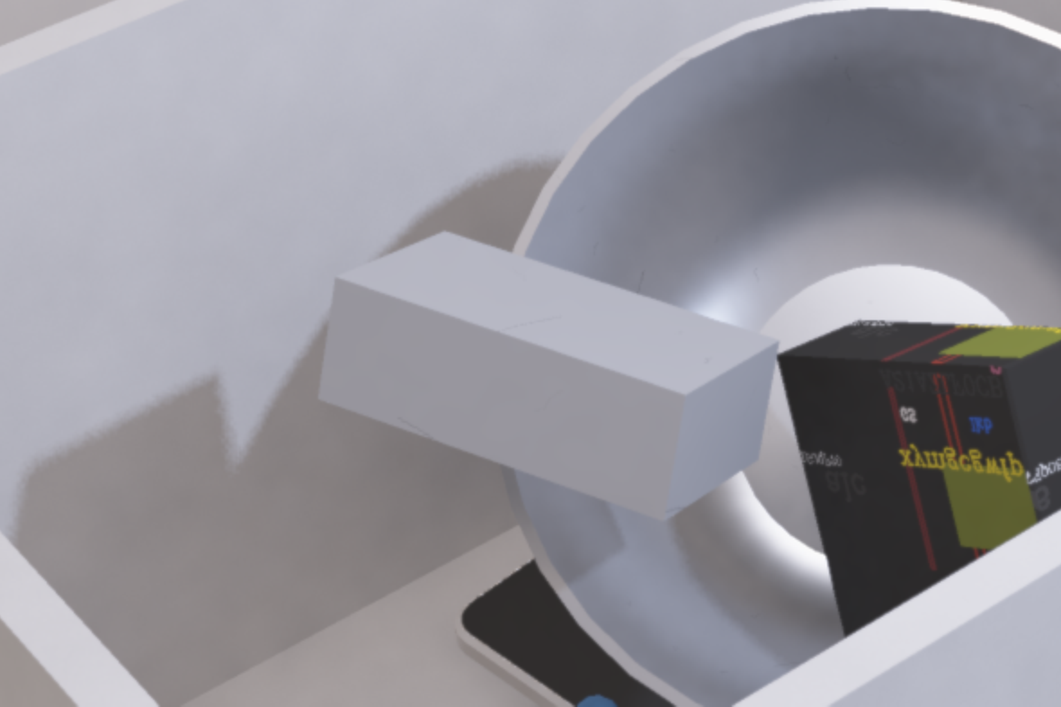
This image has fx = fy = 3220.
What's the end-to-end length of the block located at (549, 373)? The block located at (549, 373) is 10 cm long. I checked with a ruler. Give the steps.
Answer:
True size ≈ 10.0 cm, as given
No estimate is needed, so the answer is 10.0 cm.
